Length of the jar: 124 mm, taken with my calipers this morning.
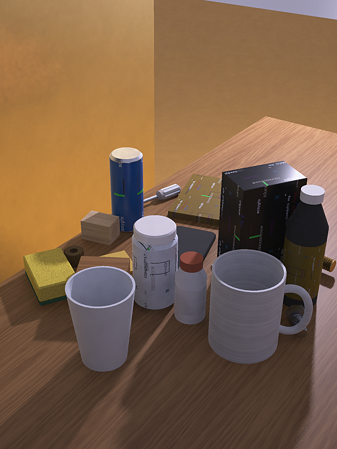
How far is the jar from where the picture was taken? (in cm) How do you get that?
True size ≈ 12.4 cm (given)
Endpoints: (154, 215), (154, 309)
Apparent size = 309 - 215 = 94 px
Focal length ≈ 620 px
Depth = focal length * true size / apparent size = 620 * 12.4 / 94 = 81.8 cm
